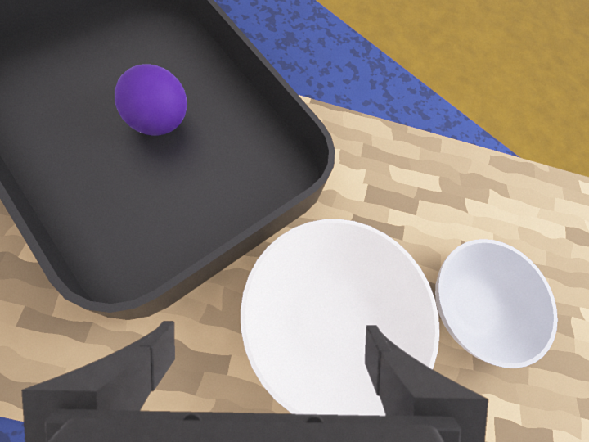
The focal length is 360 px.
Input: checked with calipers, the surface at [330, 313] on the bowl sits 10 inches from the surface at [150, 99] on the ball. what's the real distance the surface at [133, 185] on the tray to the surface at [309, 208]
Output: Around 6.9 inches.
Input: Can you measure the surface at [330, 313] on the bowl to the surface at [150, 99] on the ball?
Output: 10 inches.
